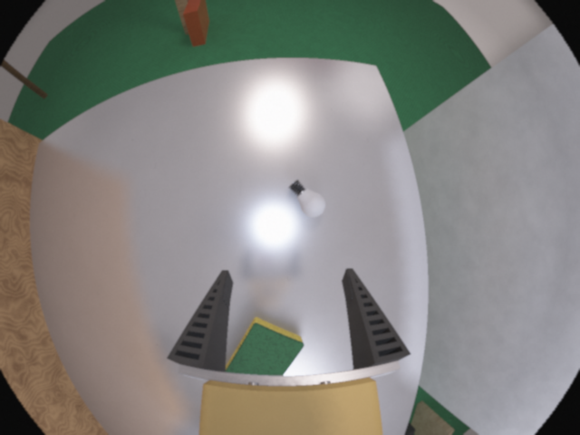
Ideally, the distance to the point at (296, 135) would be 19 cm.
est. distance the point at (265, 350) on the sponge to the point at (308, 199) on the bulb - 19.4 cm
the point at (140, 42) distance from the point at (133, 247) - 208.4 cm
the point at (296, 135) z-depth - 26.6 cm
